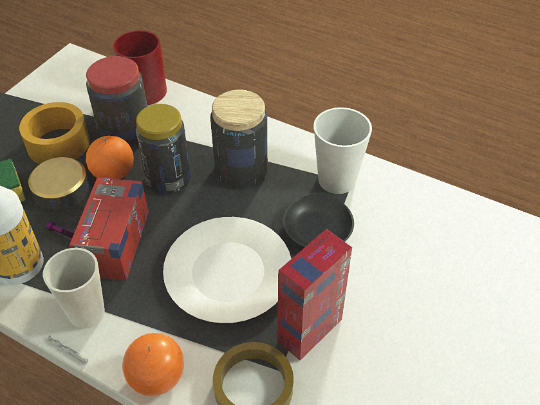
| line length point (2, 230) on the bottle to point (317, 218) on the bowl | 17 inches |
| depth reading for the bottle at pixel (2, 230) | 32.6 inches |
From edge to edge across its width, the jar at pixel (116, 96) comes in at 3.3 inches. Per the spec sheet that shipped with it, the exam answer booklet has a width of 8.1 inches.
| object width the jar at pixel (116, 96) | 3.3 inches |
